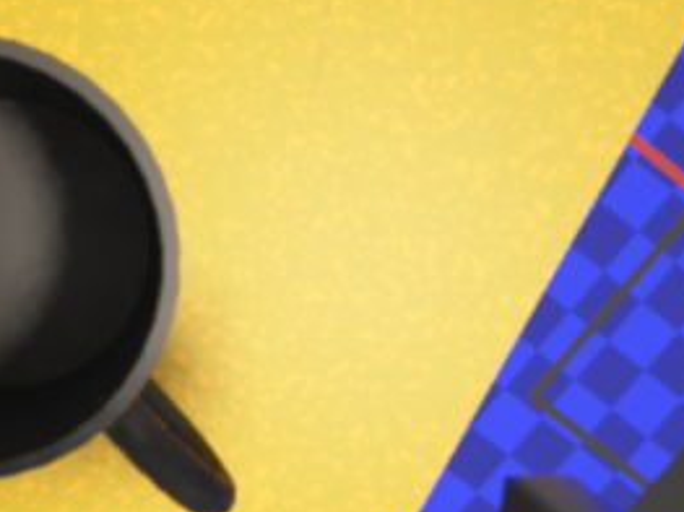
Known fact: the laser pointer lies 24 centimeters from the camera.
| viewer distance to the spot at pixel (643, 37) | 25.2 centimeters |
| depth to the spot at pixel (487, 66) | 24.3 centimeters |
